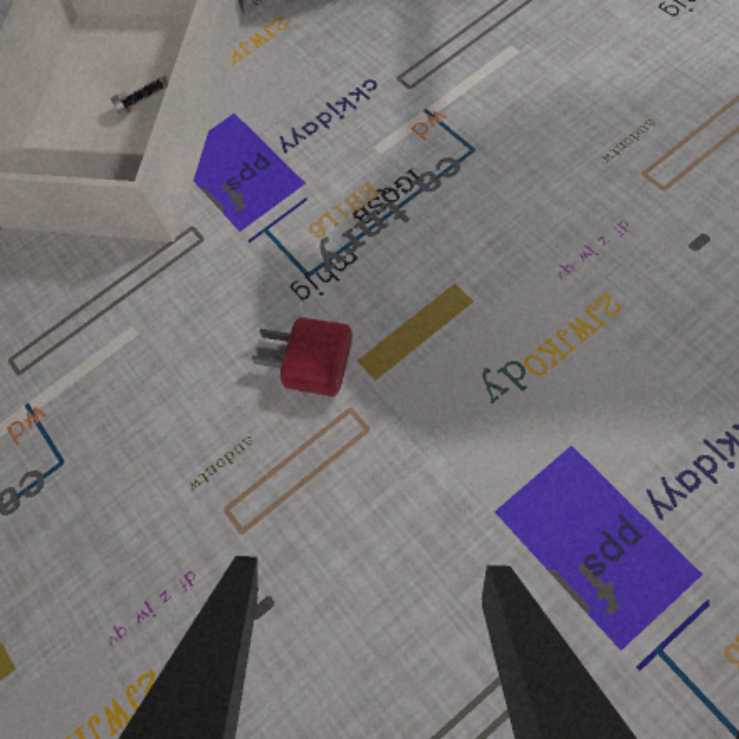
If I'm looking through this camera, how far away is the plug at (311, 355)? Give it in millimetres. The plug at (311, 355) sits about 279 mm away.
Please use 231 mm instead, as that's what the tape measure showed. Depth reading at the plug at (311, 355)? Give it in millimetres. The answer is 231 mm.
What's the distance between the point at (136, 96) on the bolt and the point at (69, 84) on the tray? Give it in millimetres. I get 41 mm.
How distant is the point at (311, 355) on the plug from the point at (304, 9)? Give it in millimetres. 181 mm
